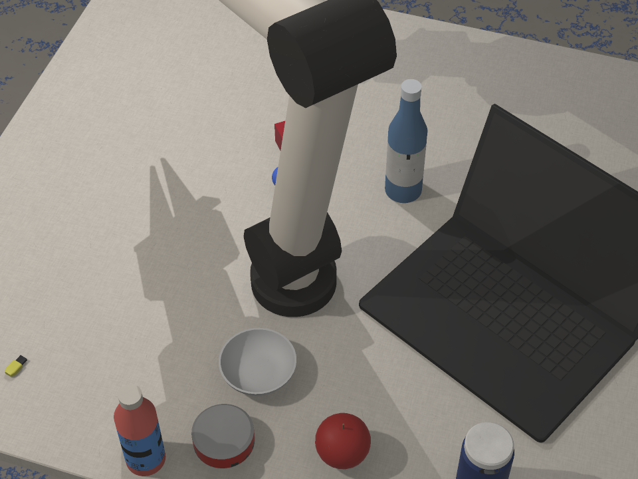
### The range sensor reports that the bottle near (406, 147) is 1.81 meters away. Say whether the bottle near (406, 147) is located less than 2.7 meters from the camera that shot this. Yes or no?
Yes

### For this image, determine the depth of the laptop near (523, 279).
1.8 meters

